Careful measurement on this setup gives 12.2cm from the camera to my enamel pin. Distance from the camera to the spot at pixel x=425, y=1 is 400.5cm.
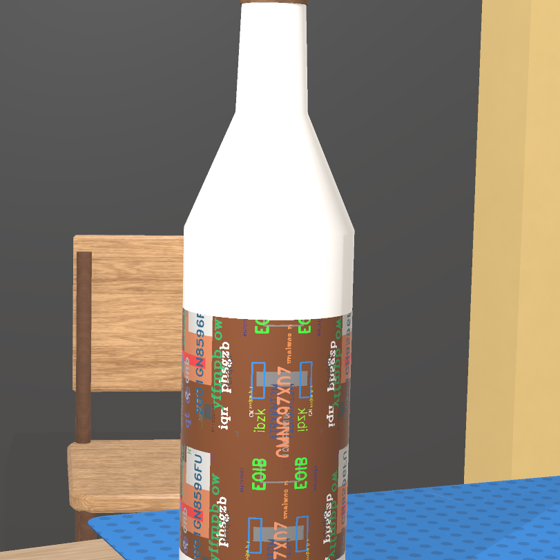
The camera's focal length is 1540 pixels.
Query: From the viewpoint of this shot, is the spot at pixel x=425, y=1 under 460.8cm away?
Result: Yes
